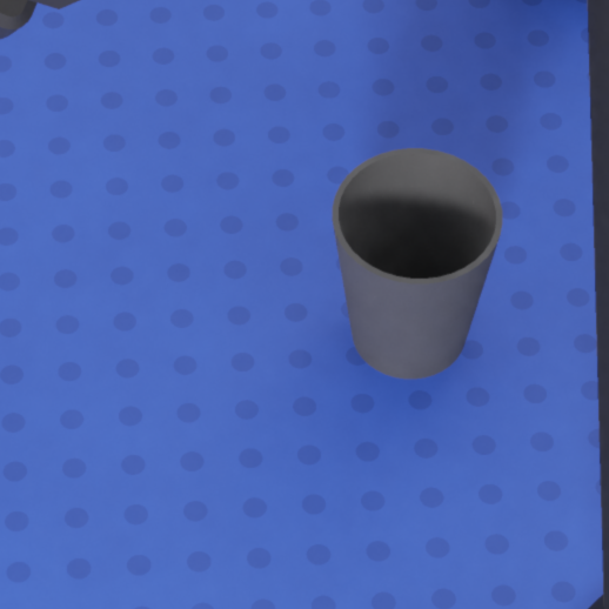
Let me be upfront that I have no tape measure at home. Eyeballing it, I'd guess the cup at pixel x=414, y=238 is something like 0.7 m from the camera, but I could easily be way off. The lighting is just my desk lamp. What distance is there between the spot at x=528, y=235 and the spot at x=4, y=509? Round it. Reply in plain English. In the real scene, the spot at x=528, y=235 and the spot at x=4, y=509 are separated by 0.3 m, point to point.
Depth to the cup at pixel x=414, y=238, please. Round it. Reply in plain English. The cup at pixel x=414, y=238 is at a depth of 1.6 m.
